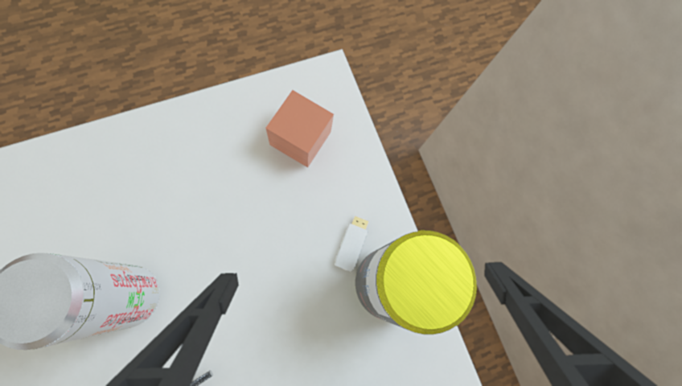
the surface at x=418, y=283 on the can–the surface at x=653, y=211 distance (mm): 370
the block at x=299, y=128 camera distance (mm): 357
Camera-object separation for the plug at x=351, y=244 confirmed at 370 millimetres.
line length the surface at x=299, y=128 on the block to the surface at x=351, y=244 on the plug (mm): 115
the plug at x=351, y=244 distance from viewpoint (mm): 370
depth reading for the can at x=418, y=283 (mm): 255
